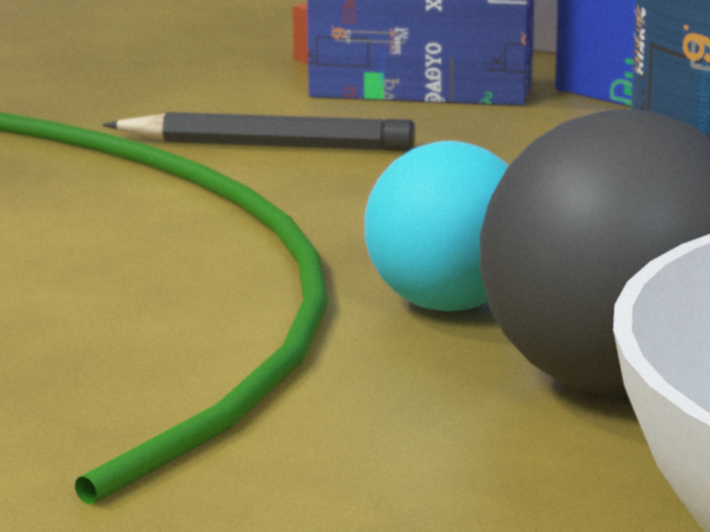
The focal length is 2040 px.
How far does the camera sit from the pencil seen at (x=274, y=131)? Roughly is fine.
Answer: 0.6 m
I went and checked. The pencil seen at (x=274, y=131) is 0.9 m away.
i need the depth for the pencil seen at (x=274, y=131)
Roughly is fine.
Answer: 0.9 m
